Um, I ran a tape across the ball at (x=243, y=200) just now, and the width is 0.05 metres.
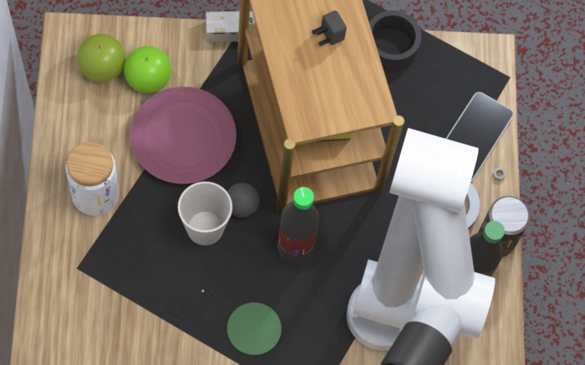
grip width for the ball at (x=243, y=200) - 0.05 metres
